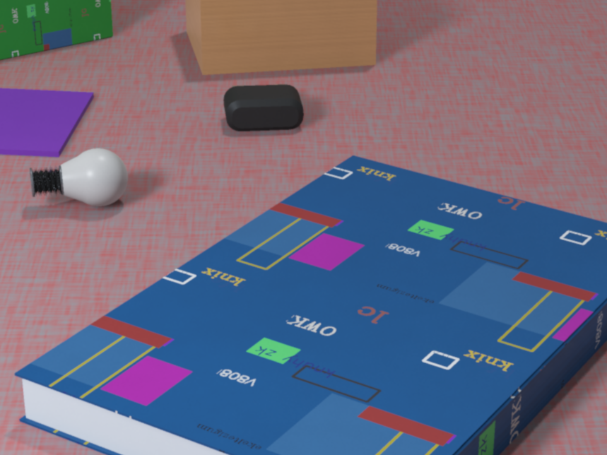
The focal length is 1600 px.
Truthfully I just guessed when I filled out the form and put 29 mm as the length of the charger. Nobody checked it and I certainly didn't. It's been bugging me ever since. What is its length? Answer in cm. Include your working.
Distance ≈ 81.0 cm
Endpoints: (225, 109), (302, 106)
Apparent size = √((302 − 225)² + (109 − 106)²) = 77 px
Actual size = distance × apparent size / focal length = 81.0 × 77 / 1600 = 3.9 cm
